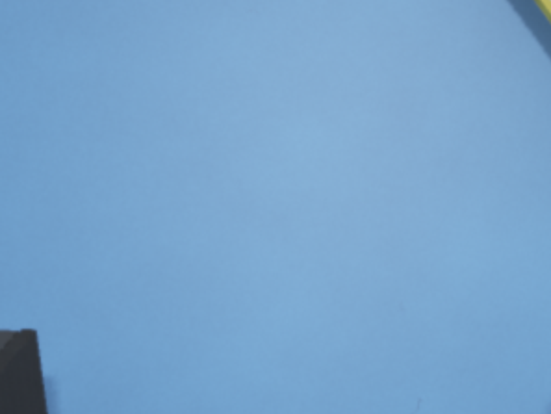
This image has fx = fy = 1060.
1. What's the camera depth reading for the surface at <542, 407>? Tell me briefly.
Estimated at 0.188 metres.
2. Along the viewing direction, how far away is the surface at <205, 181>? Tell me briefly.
Estimated at 0.191 metres.
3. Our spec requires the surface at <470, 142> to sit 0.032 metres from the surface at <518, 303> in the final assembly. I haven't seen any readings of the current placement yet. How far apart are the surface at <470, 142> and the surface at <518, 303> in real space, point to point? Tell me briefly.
Looks like 0.031 metres.
